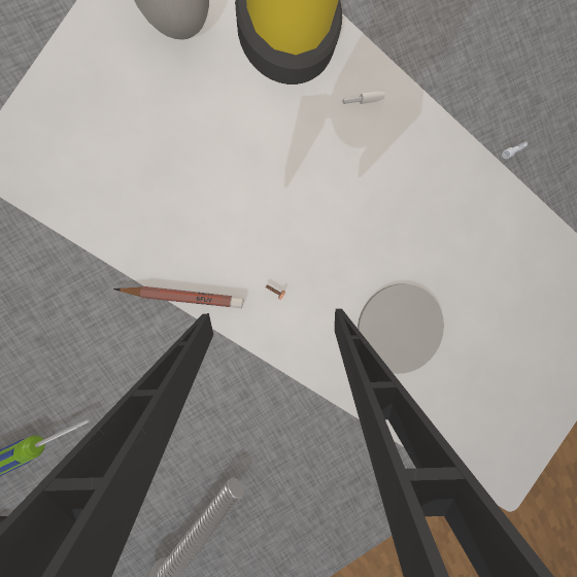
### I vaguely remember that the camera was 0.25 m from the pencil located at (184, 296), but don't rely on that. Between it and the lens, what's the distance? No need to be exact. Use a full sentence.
Along the camera's viewing axis, the pencil located at (184, 296) is 0.21 m out.

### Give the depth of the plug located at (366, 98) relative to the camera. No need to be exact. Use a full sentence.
The range from the camera to the plug located at (366, 98) is 0.22 m.

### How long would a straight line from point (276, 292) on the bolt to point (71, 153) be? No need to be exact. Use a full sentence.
The direct distance between point (276, 292) on the bolt and point (71, 153) works out to 0.21 m.

